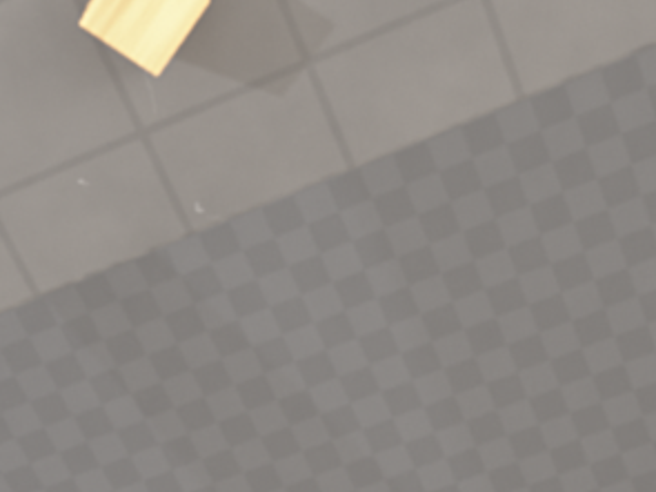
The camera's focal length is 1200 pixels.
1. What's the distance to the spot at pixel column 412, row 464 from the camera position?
1363 millimetres
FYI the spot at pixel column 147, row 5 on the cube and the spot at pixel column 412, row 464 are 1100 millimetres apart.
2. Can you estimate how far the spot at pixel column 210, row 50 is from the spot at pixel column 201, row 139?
29 millimetres
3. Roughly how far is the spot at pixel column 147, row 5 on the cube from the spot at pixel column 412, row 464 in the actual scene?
1100 millimetres
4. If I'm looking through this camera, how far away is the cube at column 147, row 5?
333 millimetres
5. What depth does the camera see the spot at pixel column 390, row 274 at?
1283 millimetres
